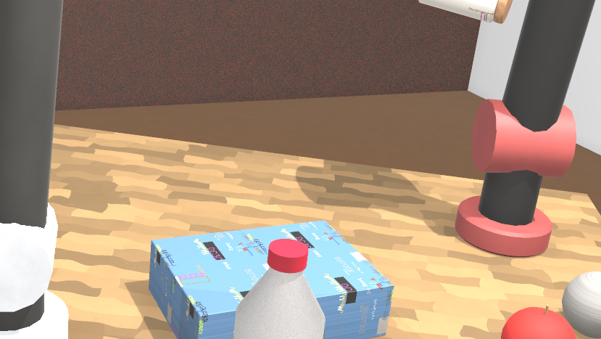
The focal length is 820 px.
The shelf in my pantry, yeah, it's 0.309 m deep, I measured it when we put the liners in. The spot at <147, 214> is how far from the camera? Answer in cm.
roughly 107.8 centimetres
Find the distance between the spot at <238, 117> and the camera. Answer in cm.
roughly 425.4 centimetres
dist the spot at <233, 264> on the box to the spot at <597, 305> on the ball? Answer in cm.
roughly 38.6 centimetres
